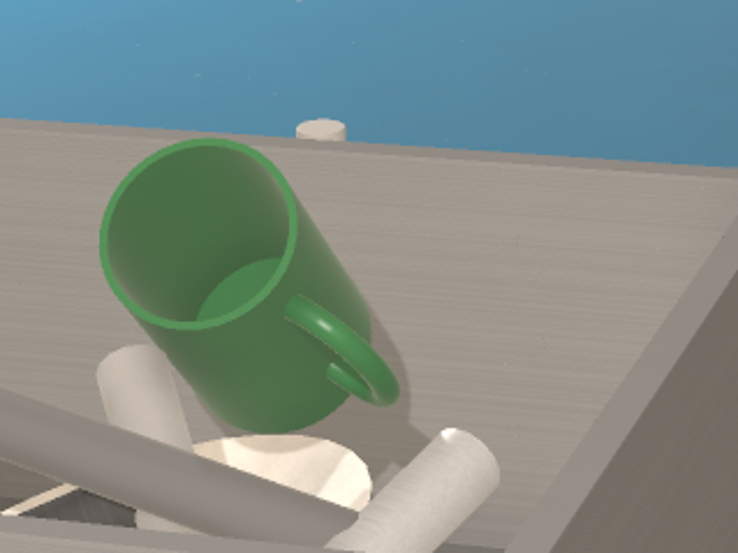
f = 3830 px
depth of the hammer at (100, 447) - 1.31 meters.
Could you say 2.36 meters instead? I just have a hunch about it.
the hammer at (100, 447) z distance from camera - 1.31 meters.
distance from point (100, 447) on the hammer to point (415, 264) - 0.27 meters.
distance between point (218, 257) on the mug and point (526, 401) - 0.18 meters.
